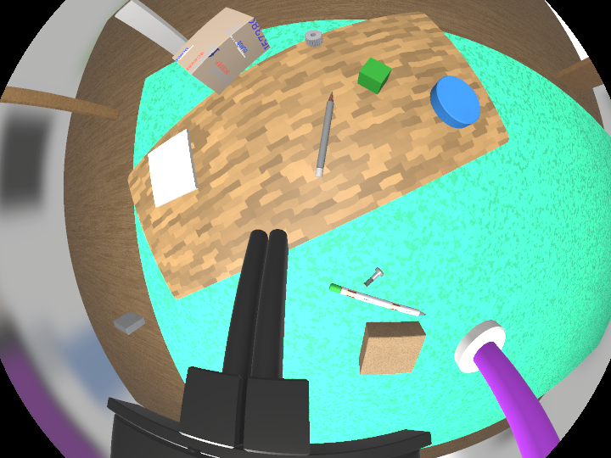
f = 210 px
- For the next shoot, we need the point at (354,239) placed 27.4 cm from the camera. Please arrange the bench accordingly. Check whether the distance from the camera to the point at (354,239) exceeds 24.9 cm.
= No.
